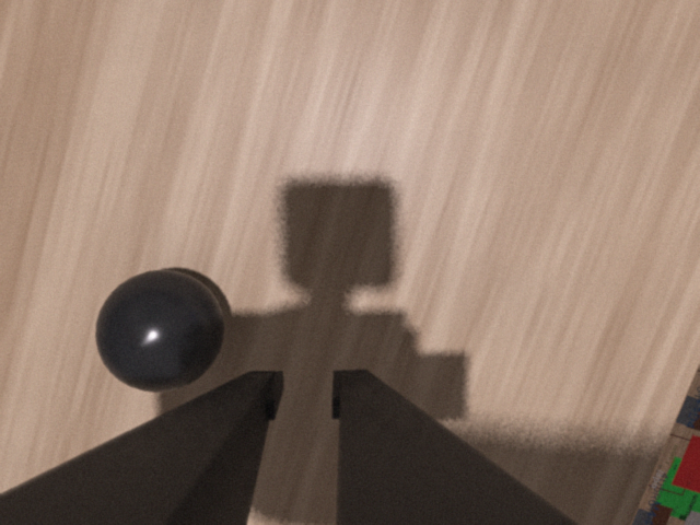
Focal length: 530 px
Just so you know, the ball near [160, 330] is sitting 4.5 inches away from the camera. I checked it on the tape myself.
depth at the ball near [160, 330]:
4.5 inches.
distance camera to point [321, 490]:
5.9 inches.
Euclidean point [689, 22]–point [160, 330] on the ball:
5.8 inches.
